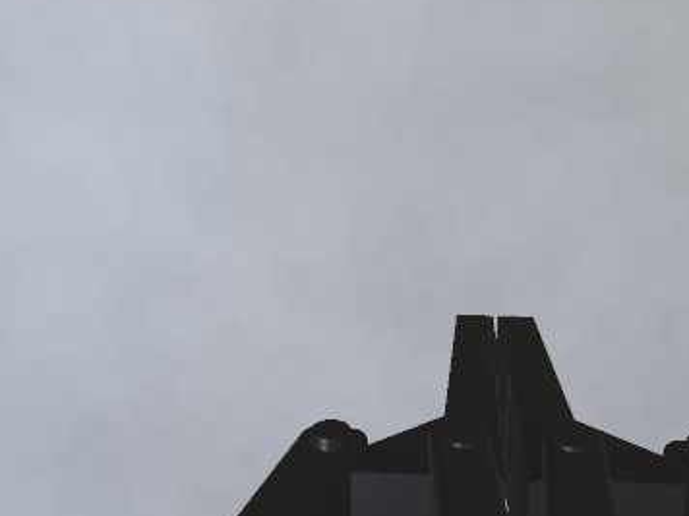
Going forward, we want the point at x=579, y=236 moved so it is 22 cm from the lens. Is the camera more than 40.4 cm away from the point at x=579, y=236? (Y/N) N
